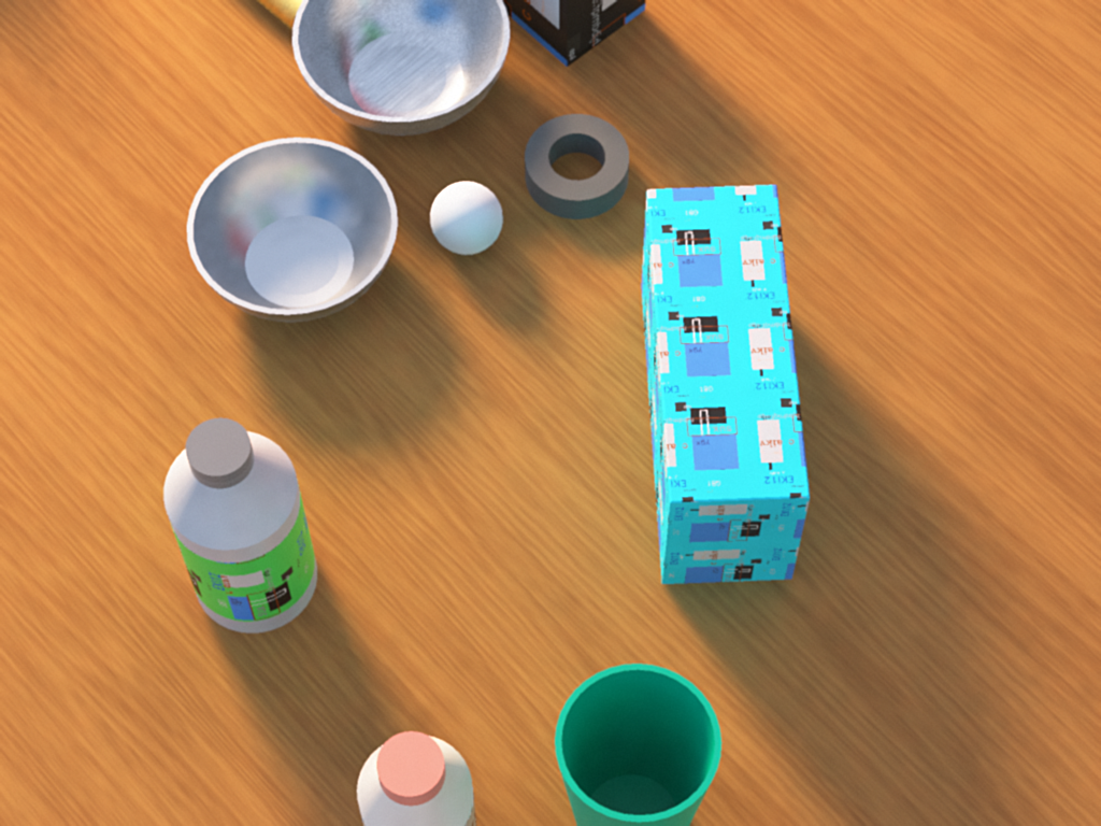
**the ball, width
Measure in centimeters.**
3.9

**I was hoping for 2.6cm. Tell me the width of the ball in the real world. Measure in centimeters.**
3.9

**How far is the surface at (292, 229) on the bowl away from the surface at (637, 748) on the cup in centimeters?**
36.6

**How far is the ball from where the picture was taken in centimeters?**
121.5

